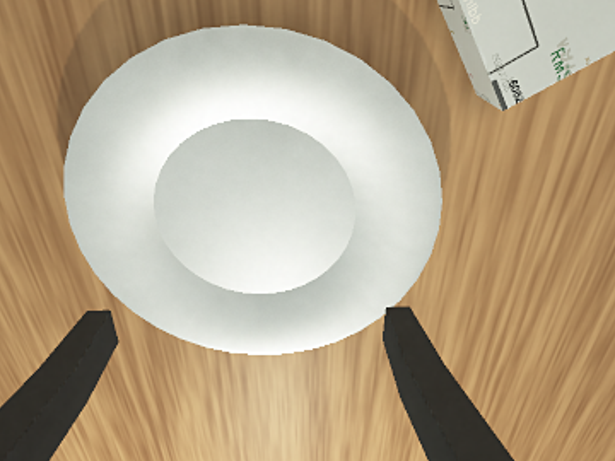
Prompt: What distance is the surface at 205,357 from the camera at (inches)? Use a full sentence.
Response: The camera is separated from the surface at 205,357 by 10.7 in.

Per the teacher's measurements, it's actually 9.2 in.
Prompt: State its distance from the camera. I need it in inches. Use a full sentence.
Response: Measured from the camera, the surface at 205,357 is 9.2 in away.

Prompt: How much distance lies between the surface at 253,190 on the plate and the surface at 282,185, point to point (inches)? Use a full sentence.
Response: As the crow flies, the surface at 253,190 on the plate to the surface at 282,185 is 0.5 in.

